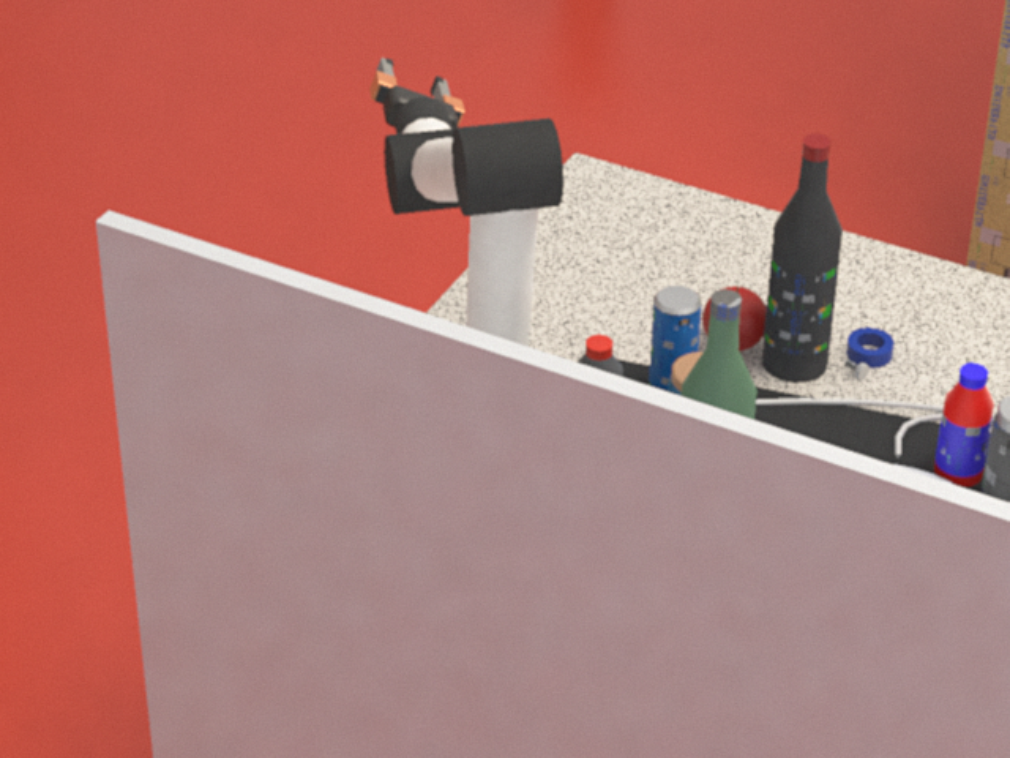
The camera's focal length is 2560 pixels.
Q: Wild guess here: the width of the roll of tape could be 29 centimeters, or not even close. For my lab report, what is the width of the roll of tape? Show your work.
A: Depth ≈ 292.6 cm
Endpoints: (848, 344), (892, 349)
Span in the image = √((892 - 848)² + (349 - 344)²) = 44 px
Real span = depth · span in the image / focal length = 292.6 · 44 / 2560 = 5.0 cm
